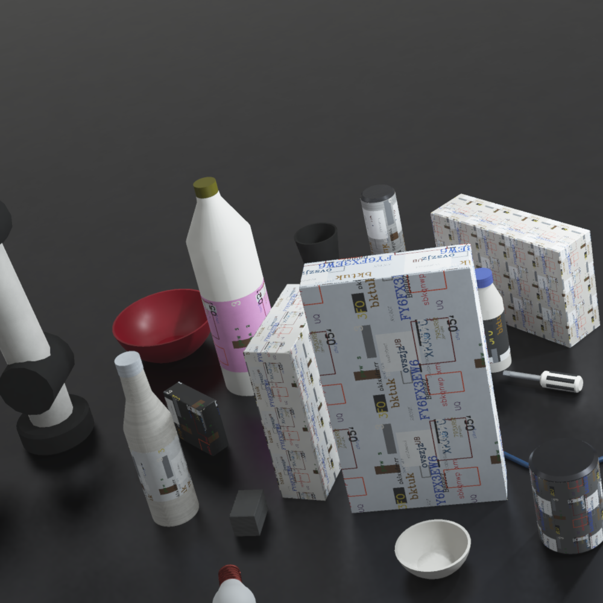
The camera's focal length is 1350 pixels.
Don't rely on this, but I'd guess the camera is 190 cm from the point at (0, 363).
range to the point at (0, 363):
209 cm
